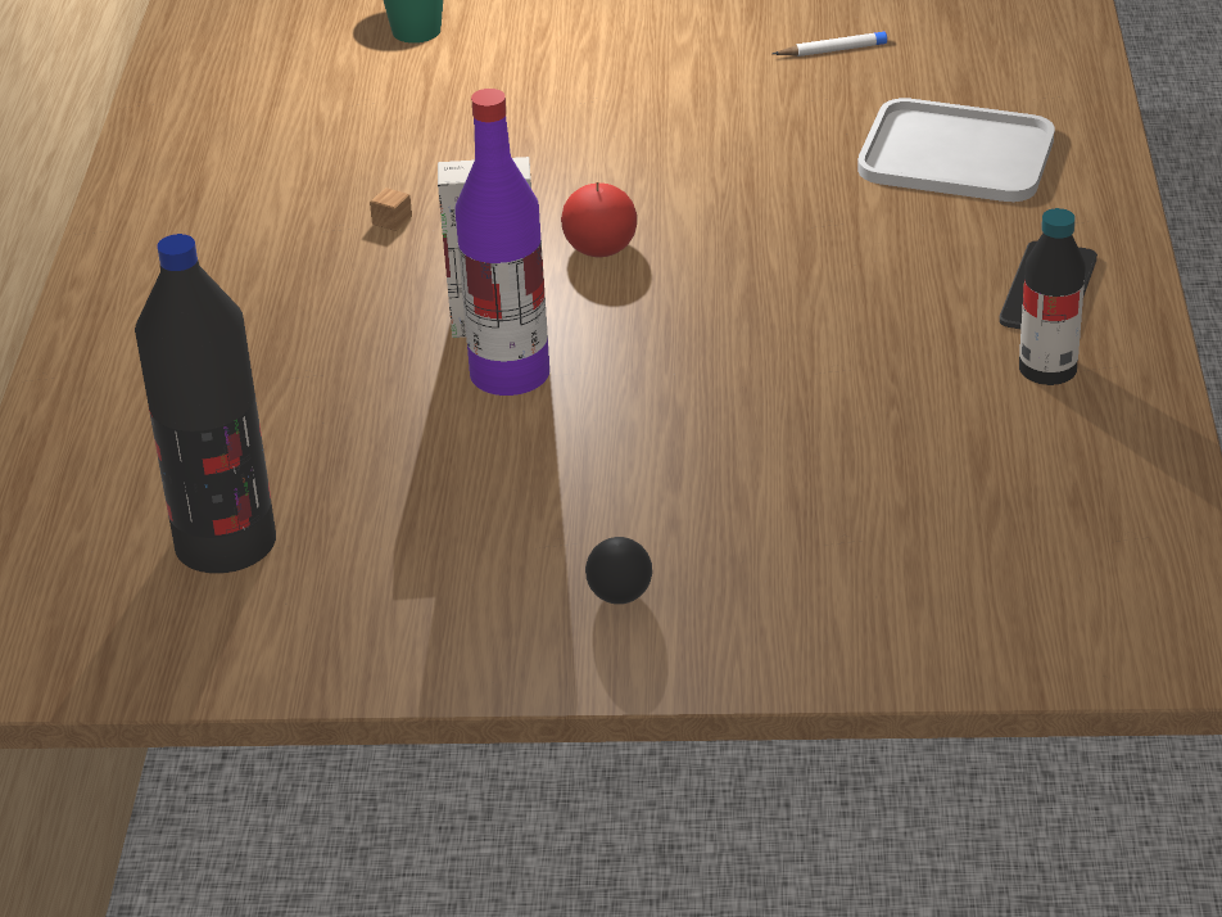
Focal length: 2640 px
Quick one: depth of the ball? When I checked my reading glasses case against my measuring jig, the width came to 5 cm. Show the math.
Actual size: about 5.5 cm
Endpoints: (585, 570), (651, 570)
Apparent size = 651 - 585 = 66 px
Depth = focal length * actual size / apparent size = 2640 * 5.5 / 66 = 220.0 cm
